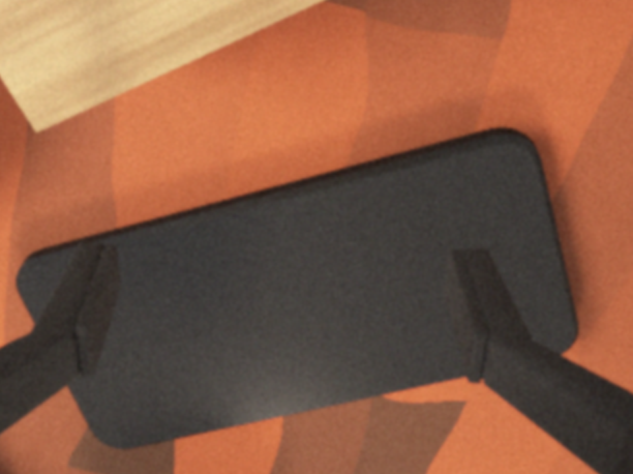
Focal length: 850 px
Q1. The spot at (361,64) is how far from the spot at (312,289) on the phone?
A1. 6.6 cm

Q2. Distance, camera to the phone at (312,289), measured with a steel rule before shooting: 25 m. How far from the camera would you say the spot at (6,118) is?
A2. 23.2 cm

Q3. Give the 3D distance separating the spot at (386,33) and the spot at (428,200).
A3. 4.6 cm

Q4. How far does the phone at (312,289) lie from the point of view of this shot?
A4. I think there's been a mix-up: it looks like 24.7 cm, not 25 m.

